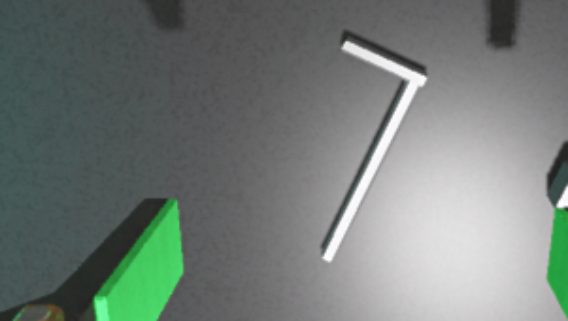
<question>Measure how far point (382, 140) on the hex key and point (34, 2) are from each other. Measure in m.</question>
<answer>0.14 meters</answer>
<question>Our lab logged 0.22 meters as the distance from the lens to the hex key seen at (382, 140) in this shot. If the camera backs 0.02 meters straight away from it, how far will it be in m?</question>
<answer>0.24 meters</answer>
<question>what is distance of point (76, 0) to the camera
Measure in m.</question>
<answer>0.23 meters</answer>
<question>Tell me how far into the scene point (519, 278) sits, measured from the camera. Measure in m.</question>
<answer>0.24 meters</answer>
